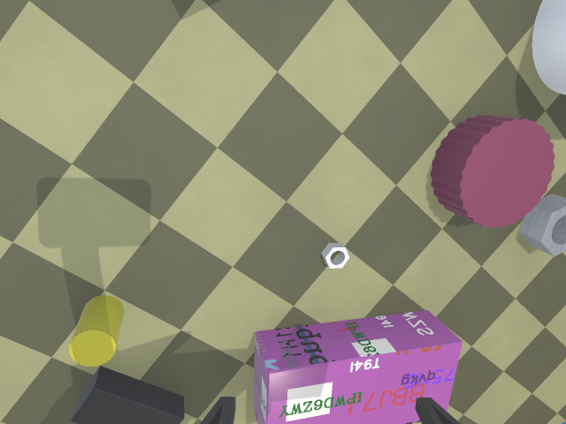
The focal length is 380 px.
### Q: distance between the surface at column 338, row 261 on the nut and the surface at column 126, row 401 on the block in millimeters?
133

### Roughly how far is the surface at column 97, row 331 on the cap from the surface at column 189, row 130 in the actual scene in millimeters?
98

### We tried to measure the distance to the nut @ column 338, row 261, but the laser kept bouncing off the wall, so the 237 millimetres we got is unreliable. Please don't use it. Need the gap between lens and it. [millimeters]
218

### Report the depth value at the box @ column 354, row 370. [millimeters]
205

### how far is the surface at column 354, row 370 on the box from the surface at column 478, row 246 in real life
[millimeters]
115

